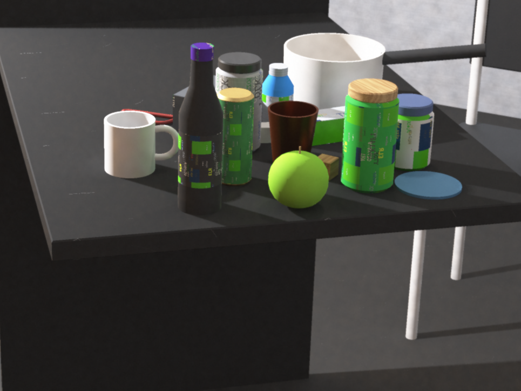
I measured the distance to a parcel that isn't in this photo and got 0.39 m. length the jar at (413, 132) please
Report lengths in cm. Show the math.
Distance ≈ 189.9 cm
Endpoints: (412, 170), (416, 94)
Size in pixels = √((416 − 412)² + (170 − 94)²) = 76 px
Focal length ≈ 1280 px
True size = distance × size in pixels ÷ focal length = 189.9 × 76 ÷ 1280 = 11.3 cm
